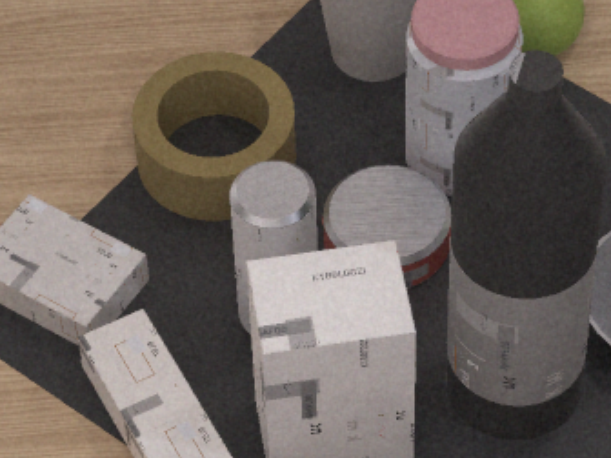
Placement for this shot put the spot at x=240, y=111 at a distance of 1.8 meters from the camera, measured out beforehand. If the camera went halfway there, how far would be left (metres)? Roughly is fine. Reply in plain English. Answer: That comes to 0.9 meters.
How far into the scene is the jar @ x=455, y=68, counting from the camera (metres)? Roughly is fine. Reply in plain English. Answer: 1.7 meters.
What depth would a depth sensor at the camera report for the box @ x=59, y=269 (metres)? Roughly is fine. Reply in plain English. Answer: Depth: 1.7 meters.
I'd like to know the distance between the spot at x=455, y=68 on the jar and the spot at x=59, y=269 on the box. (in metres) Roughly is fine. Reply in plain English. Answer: Straight line: 0.3 meters.
